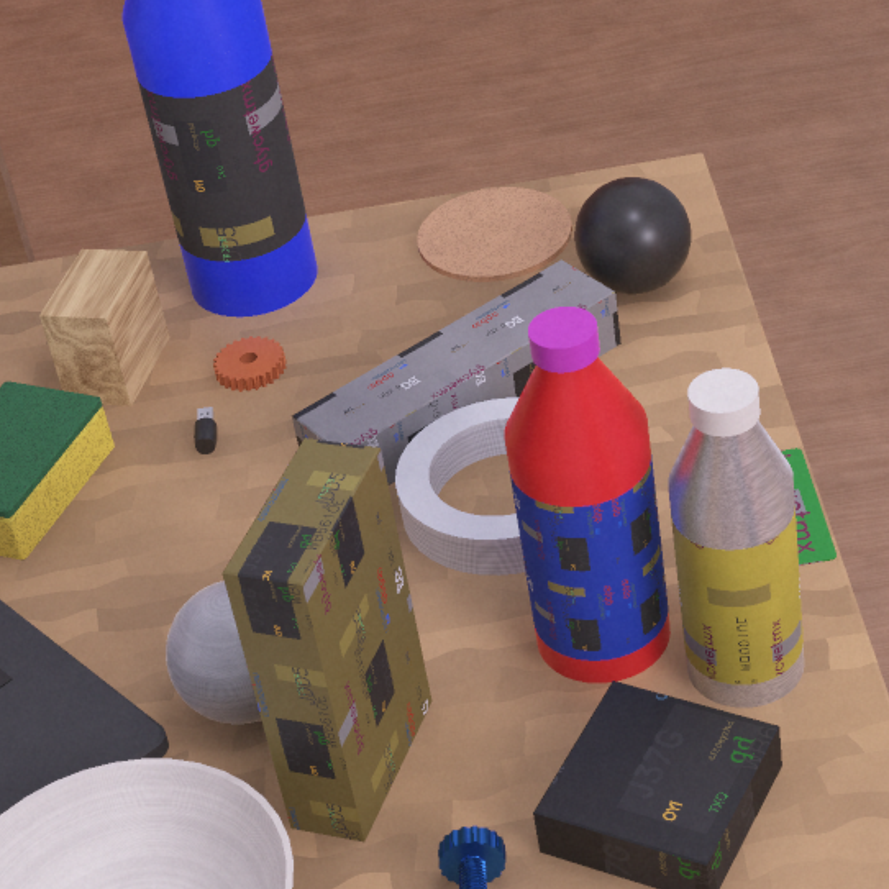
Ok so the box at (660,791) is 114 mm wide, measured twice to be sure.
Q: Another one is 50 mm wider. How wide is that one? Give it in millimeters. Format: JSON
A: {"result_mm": 164}
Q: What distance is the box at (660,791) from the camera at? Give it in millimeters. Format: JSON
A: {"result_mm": 1296}
